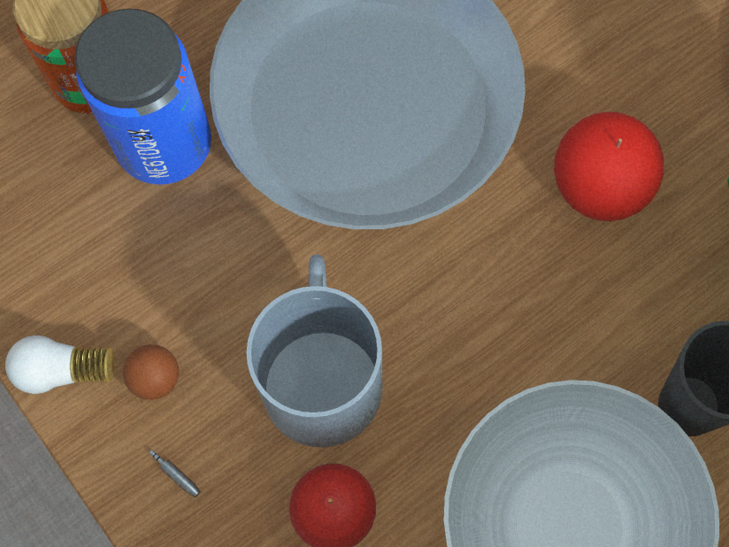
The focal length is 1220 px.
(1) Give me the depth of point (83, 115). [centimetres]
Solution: 97.7 cm
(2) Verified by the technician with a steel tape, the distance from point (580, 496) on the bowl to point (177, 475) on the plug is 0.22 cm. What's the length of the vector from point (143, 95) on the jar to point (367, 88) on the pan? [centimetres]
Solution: 21.7 cm
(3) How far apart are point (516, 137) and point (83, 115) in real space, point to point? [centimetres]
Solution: 34.1 cm
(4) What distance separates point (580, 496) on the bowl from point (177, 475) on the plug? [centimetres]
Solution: That 0.22 cm doesn't fit this picture. I'd estimate 28.8 cm.
